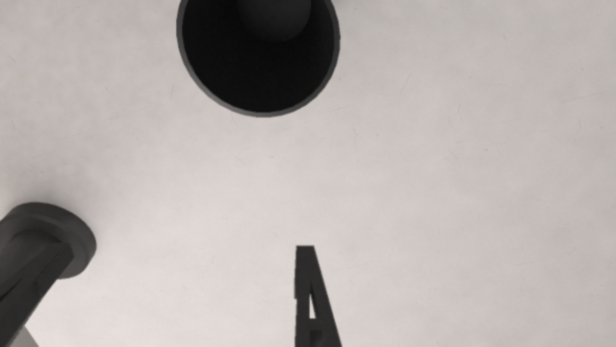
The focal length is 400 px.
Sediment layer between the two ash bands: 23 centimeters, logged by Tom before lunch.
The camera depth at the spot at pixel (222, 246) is 42 centimeters.
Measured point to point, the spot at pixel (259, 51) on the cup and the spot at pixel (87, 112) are 16 centimeters apart.
